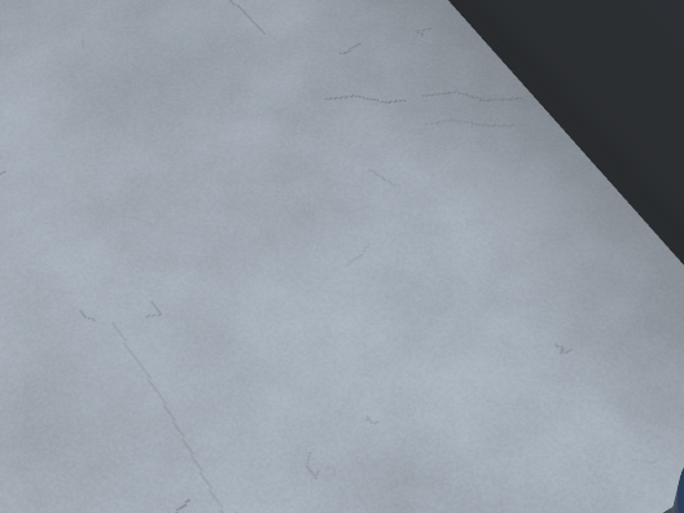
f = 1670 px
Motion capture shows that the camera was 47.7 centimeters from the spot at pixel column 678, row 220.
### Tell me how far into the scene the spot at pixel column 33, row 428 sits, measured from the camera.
48 centimeters from the camera.

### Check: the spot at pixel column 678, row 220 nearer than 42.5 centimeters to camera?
no

